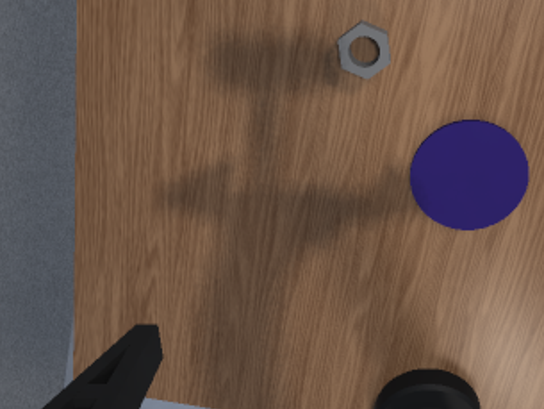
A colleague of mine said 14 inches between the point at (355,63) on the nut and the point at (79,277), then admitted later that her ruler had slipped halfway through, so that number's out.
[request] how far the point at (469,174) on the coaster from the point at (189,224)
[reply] roughly 8.4 inches
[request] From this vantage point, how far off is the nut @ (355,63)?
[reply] roughly 13.7 inches
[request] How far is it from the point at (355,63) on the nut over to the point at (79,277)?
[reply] roughly 11.2 inches
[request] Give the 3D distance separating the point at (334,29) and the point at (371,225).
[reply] roughly 5.9 inches
